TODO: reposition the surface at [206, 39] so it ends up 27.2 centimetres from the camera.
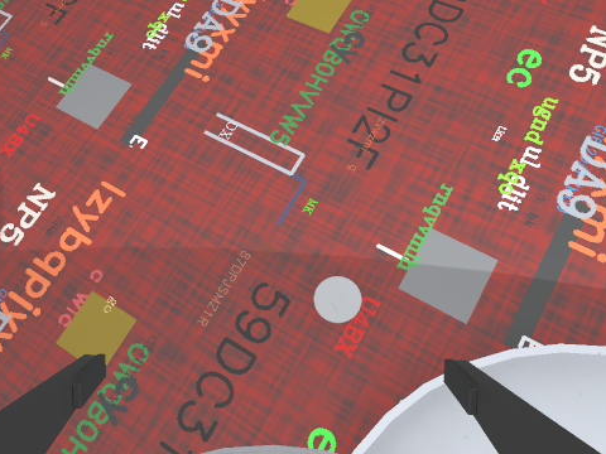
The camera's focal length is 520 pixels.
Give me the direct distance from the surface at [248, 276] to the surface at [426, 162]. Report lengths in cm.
I'd say 11 centimetres.

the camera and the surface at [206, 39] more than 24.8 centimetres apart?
Yes

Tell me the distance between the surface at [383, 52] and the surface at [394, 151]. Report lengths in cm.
Roughly 6.5 centimetres.

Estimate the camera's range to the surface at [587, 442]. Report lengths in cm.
I'd estimate 21.2 centimetres.

